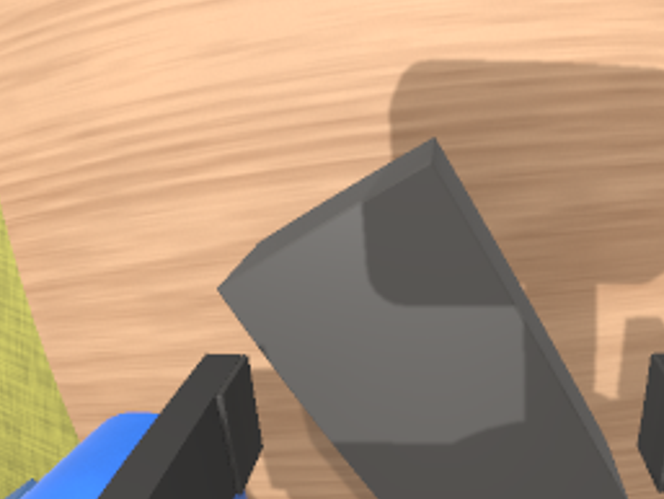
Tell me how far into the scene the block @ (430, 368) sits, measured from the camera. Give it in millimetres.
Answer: 129 mm
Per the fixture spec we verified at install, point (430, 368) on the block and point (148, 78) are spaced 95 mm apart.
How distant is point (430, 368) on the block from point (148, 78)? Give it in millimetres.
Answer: 95 mm
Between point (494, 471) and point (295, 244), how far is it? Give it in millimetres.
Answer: 65 mm
